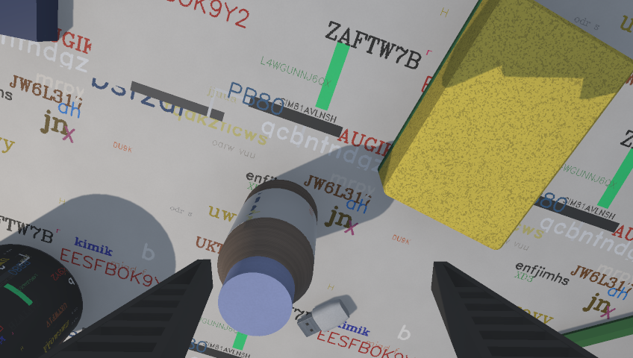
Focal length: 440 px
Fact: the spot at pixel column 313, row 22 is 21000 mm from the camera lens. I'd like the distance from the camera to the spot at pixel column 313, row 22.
That 21000 mm doesn't fit this picture. I'd estimate 228 mm.
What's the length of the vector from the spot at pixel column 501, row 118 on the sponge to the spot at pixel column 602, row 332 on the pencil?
166 mm
